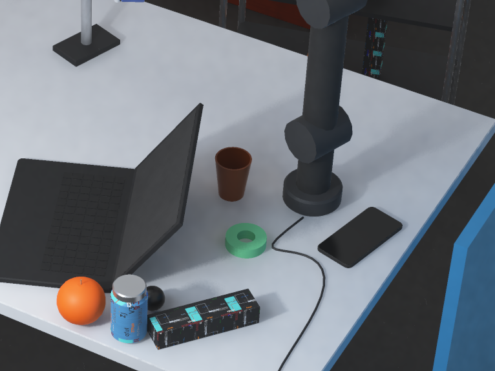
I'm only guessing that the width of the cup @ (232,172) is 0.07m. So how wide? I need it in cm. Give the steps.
Distance ≈ 344.7 cm
Endpoints: (216, 174), (248, 174)
Span in pixels = 248 - 216 = 32 px
Focal length ≈ 1950 px
Physical span = distance × span in pixels / focal length = 344.7 × 32 / 1950 = 5.7 cm
